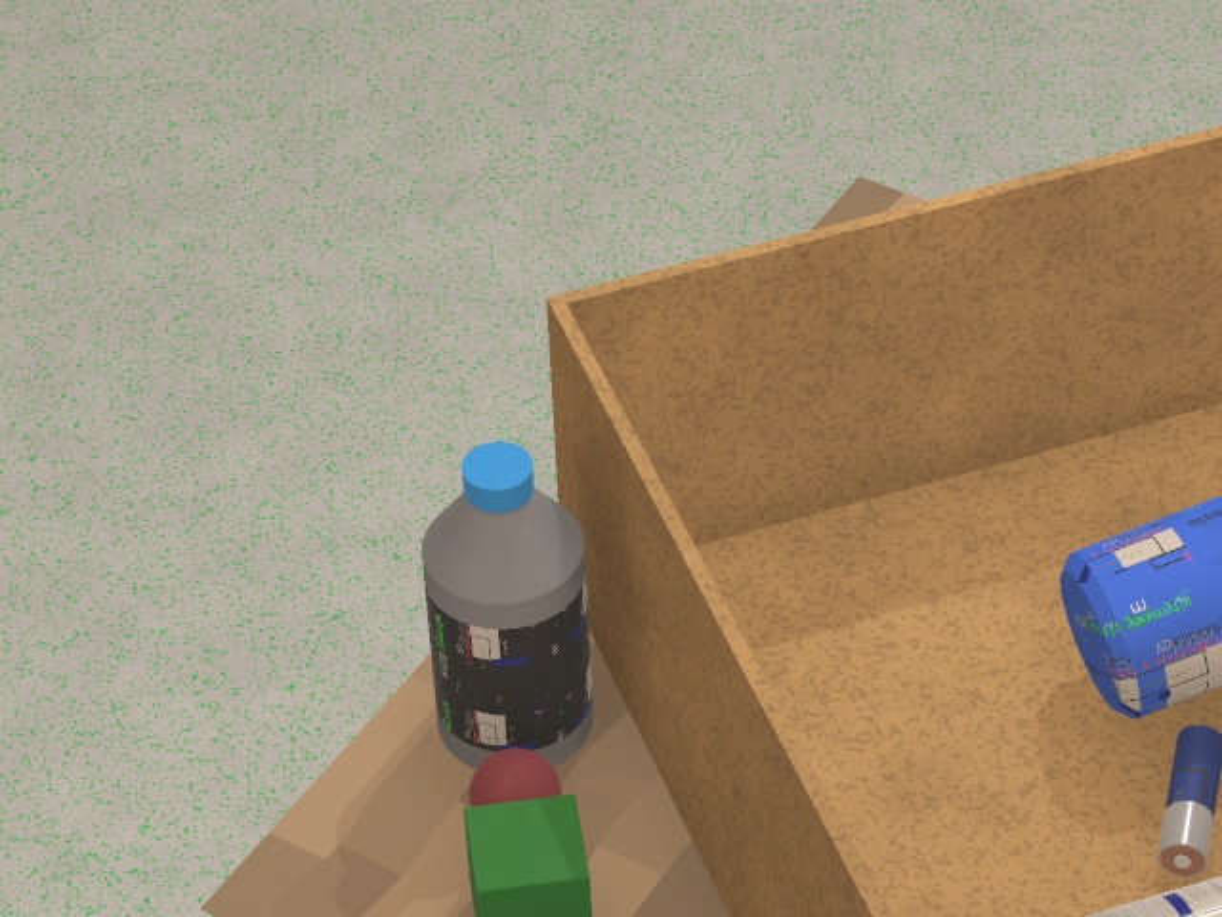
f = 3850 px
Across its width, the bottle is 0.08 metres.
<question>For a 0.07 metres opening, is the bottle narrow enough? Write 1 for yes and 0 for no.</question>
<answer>0</answer>
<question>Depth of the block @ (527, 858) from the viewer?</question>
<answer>1.88 metres.</answer>
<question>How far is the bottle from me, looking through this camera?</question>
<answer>1.92 metres.</answer>
